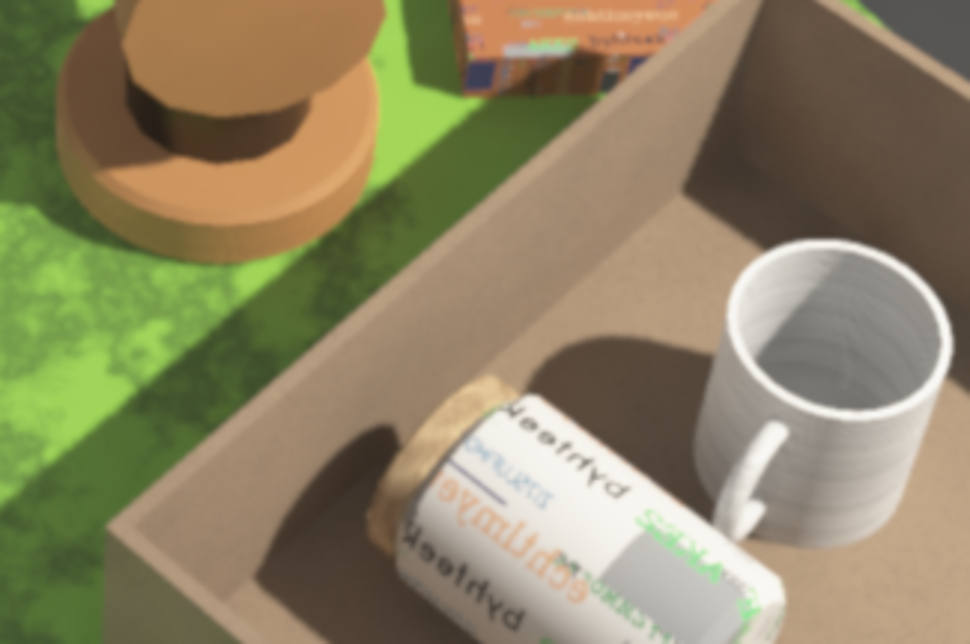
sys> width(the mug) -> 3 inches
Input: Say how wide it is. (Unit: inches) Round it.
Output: 3 inches
